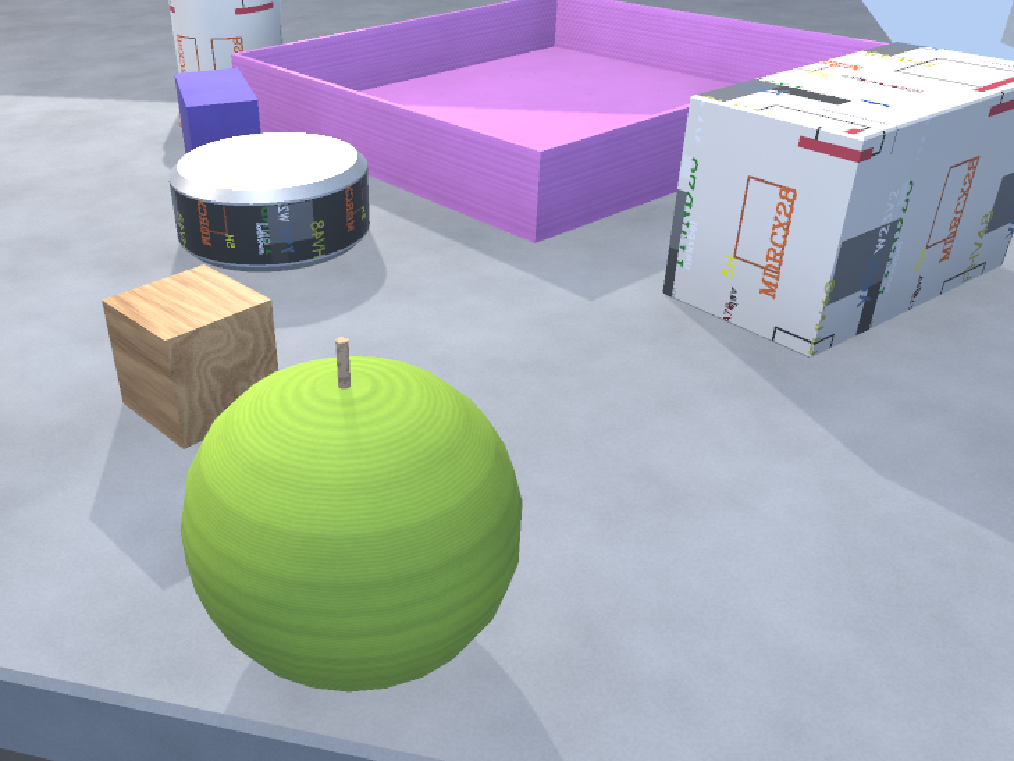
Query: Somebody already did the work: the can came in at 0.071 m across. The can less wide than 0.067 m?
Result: No.
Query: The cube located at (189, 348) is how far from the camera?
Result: 0.248 m.
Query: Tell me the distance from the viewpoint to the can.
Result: 0.337 m.
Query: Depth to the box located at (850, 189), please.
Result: 0.26 m.
